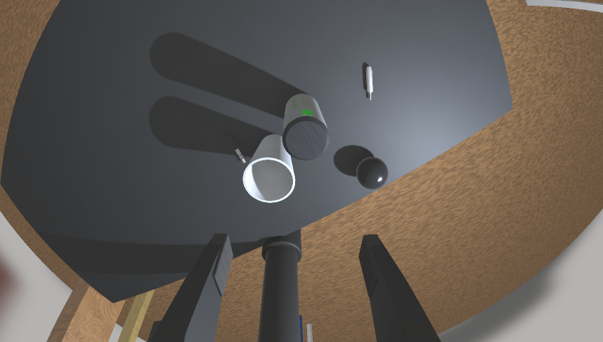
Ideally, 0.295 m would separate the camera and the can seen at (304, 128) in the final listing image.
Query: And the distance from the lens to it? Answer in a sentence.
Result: It's 0.26 m away.
